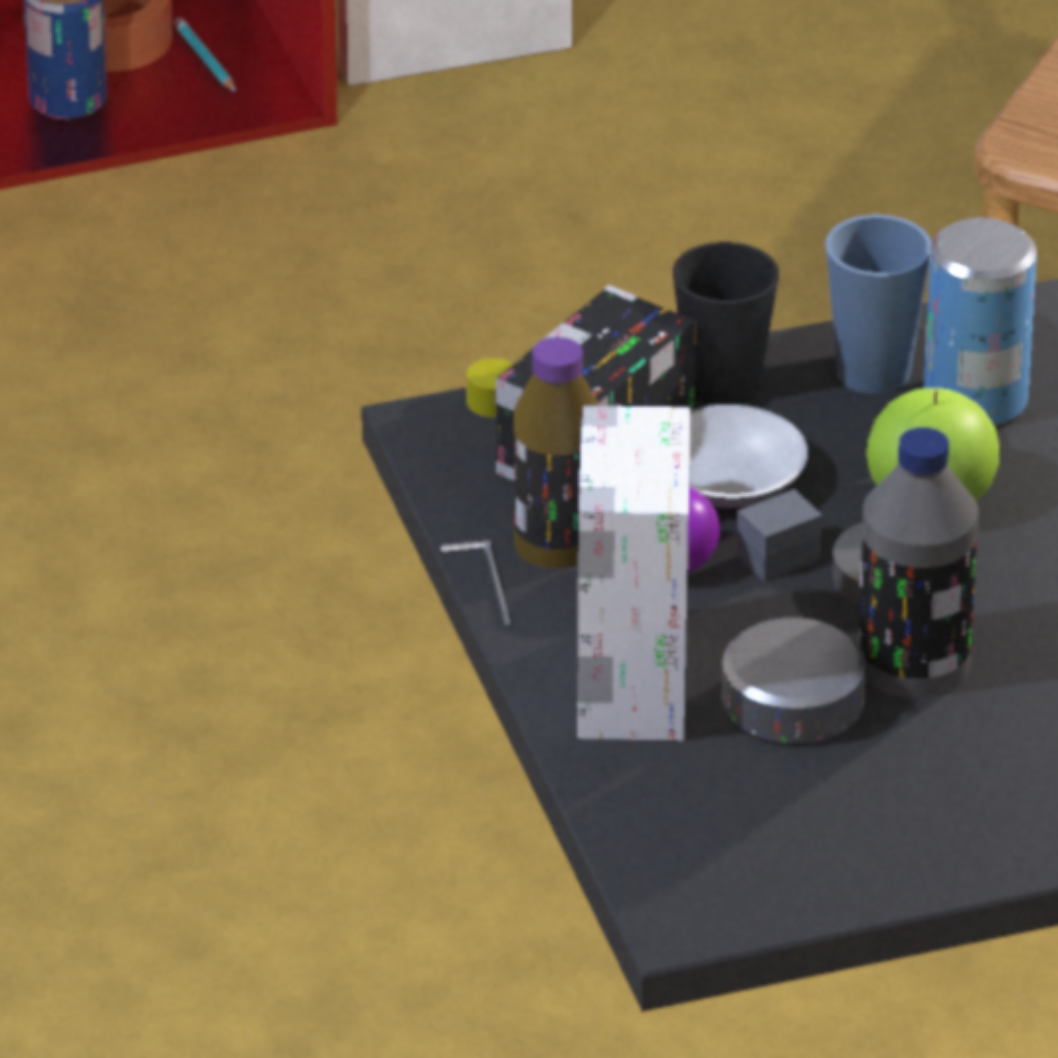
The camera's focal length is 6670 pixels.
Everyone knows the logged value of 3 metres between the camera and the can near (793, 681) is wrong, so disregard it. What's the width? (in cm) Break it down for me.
Depth ≈ 396.4 cm
Opposite edges: (722, 680), (863, 680)
Apparent size = 863 - 722 = 141 px
Real size = depth × apparent size / focal length = 396.4 × 141 / 6670 = 8.4 cm
